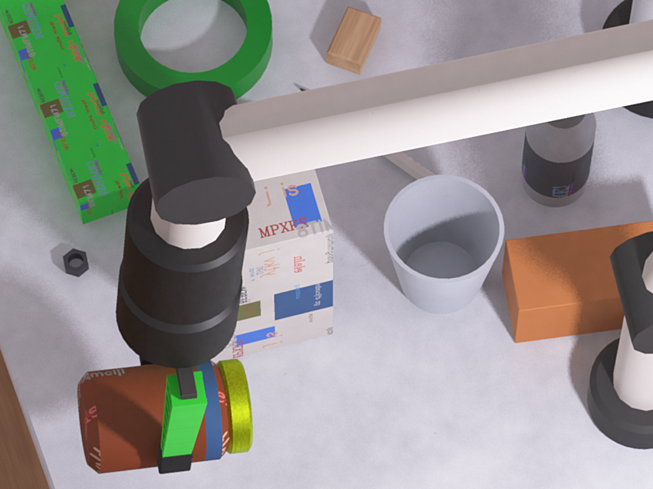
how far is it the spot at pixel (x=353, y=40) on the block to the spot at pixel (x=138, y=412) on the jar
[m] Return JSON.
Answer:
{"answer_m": 0.39}
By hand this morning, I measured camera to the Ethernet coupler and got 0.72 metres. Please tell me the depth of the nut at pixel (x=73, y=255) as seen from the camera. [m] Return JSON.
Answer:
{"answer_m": 2.35}
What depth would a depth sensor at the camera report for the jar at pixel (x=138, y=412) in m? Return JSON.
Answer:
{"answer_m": 2.13}
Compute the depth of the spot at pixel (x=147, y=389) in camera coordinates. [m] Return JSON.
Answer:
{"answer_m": 2.14}
